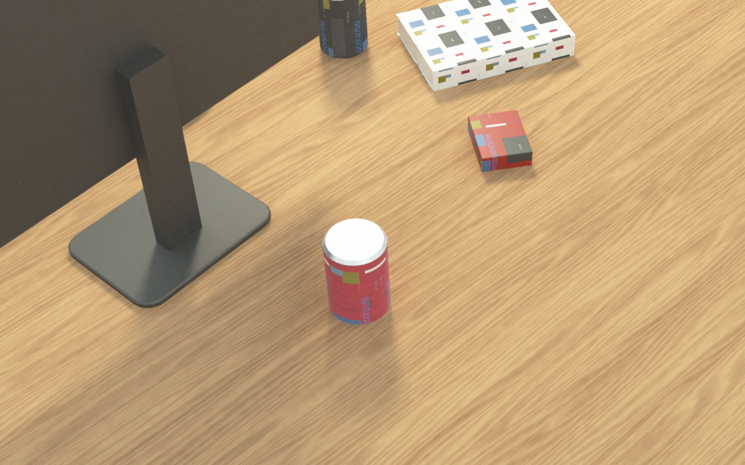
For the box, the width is 0.07 m.
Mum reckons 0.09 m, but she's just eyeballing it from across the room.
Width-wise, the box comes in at 0.07 m.
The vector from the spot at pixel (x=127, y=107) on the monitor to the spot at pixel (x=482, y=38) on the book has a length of 0.6 m.
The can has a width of 0.07 m.
